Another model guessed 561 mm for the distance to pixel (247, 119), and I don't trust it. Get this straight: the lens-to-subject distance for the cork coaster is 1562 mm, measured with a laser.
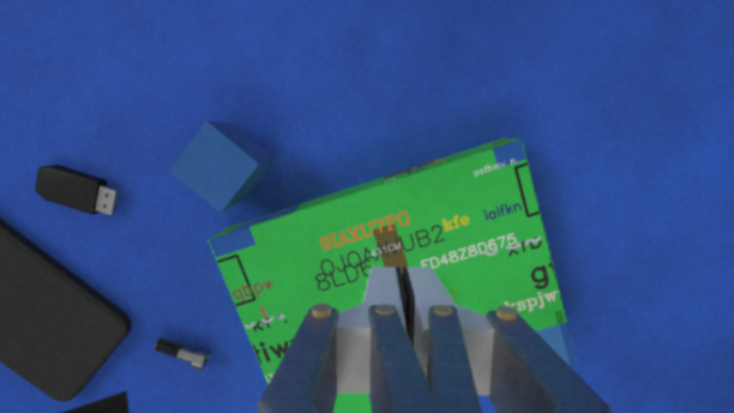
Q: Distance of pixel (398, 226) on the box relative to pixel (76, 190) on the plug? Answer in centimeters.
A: 17.3 cm
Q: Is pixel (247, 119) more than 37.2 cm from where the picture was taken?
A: no
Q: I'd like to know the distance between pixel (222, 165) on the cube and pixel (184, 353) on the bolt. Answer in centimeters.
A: 11.8 cm
